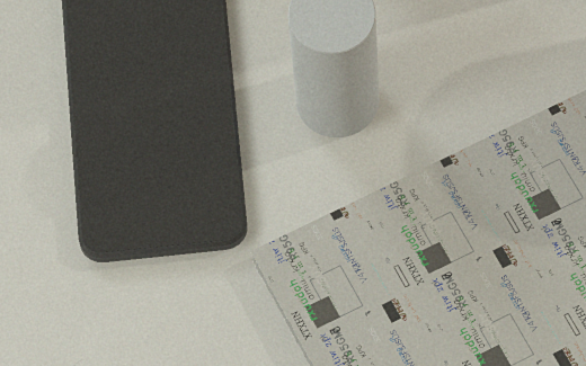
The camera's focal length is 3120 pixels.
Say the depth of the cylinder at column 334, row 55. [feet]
Approximately 4.3 feet
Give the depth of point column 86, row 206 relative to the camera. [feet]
Approximately 4.5 feet
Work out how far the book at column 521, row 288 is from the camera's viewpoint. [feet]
Approximately 4.4 feet
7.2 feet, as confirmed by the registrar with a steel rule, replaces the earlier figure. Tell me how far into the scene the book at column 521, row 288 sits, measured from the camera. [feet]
7.2 feet
